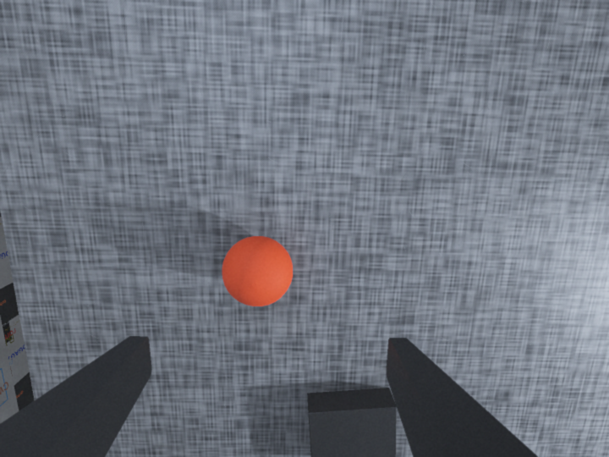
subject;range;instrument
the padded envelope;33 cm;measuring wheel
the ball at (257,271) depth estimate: 27.7 cm
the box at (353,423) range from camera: 34.6 cm
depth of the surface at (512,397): 37.9 cm
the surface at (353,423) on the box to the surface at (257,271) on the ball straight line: 18.6 cm
